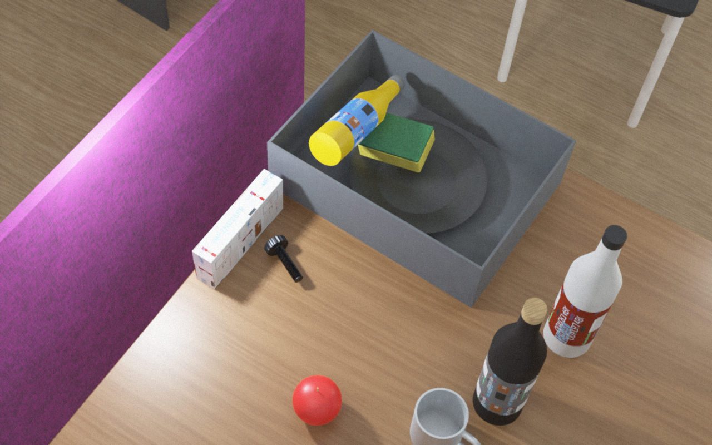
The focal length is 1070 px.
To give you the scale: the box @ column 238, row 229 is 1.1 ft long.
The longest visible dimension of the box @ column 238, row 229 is 1.1 ft.
